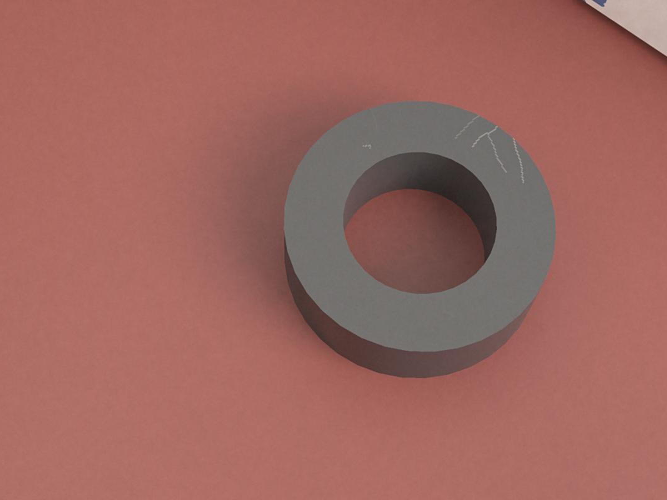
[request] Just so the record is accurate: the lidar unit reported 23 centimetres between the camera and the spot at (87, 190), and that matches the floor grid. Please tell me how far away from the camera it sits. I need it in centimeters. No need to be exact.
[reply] 23 centimetres
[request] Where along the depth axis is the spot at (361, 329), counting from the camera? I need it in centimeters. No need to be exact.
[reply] 21 centimetres
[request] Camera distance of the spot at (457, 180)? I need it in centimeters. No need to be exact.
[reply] 22 centimetres
